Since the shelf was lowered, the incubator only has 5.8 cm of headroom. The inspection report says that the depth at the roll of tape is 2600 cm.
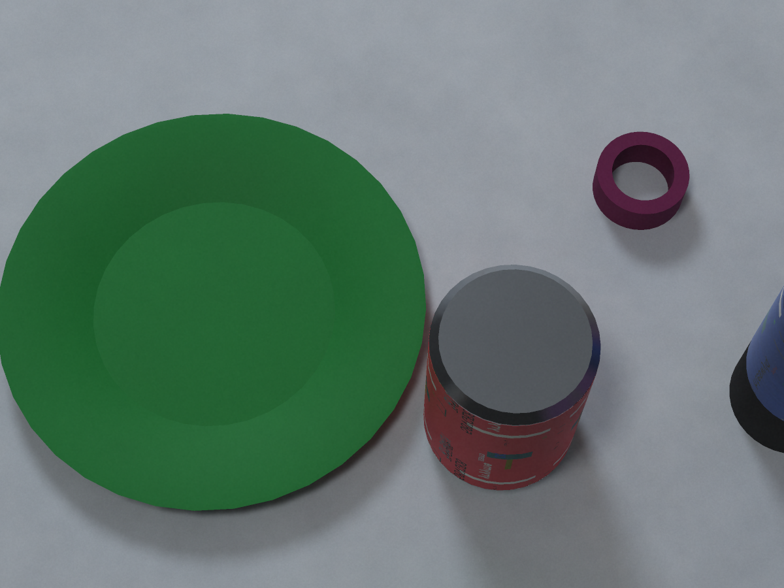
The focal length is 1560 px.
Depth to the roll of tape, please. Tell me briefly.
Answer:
That 2600 cm doesn't fit this picture. I'd estimate 81.3 cm.
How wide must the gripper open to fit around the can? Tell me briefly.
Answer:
roughly 7.1 cm
